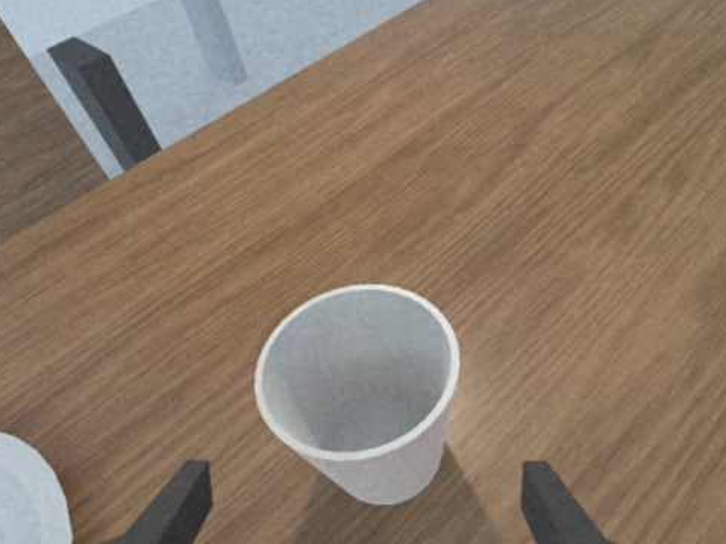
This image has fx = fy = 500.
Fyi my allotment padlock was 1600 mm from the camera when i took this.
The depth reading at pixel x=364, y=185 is 431 mm.
